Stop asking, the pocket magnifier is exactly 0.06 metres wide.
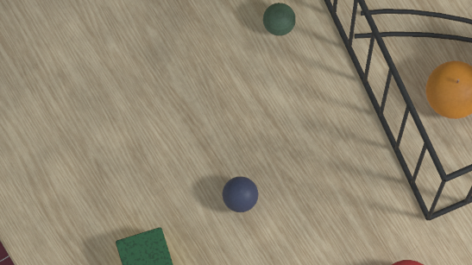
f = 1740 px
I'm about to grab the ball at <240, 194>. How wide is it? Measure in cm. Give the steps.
Depth ≈ 204.4 cm
Edge pixels: (222, 194), (257, 194)
Apparent size = 257 − 222 = 35 px
Actual size = depth × apparent size ÷ focal length = 204.4 × 35 ÷ 1740 = 4.1 cm
